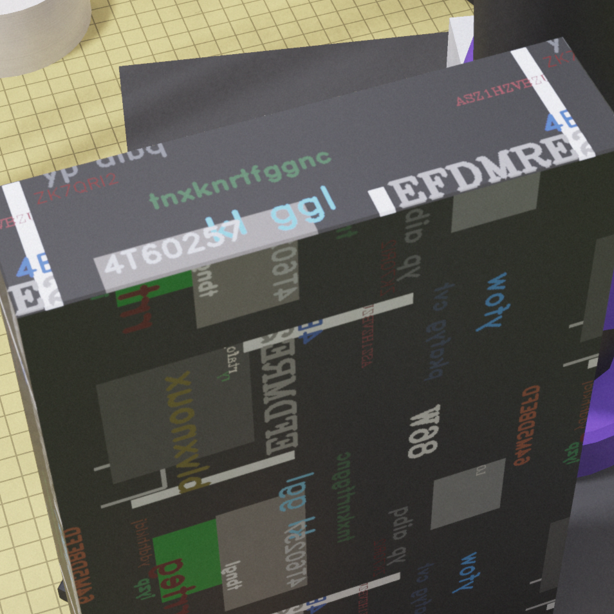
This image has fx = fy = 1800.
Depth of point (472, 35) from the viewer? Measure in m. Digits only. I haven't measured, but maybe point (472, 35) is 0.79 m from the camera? 1.003
